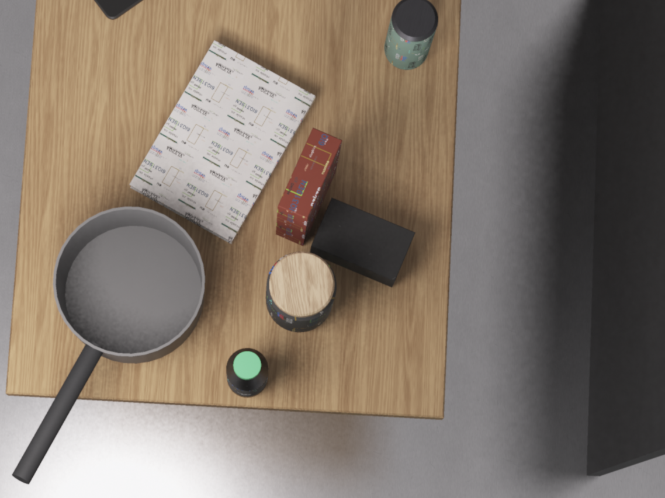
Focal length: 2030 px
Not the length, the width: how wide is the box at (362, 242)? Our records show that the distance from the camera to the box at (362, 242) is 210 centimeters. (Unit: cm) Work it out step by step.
Distance from the camera: about 210.0 cm (from the question)
Endpoints: (350, 270), (373, 215)
Size in pixels = sqrt((373 - 350)^2 + (270 - 215)^2) = 60 px
Physical size = distance from the camera * size in pixels / focal length = 210.0 * 60 / 2030 = 6.2 cm
